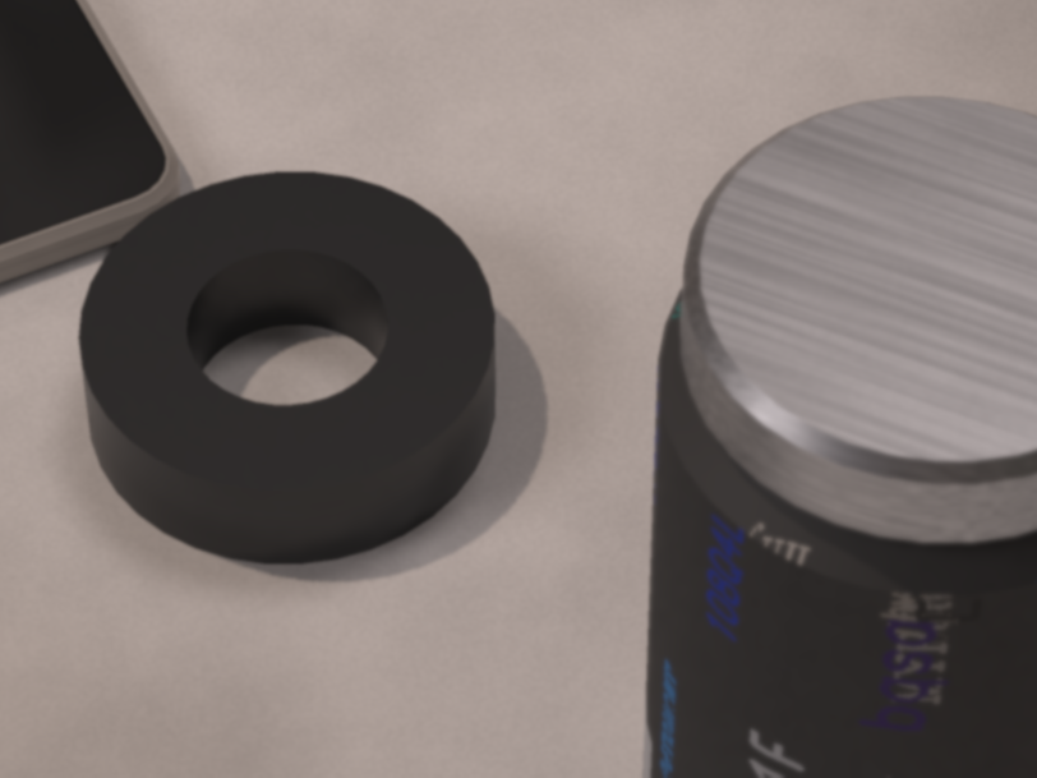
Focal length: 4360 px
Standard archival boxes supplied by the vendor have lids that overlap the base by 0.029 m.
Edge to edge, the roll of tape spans 0.065 m.
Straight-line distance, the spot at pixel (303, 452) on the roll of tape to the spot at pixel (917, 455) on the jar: 0.189 m.
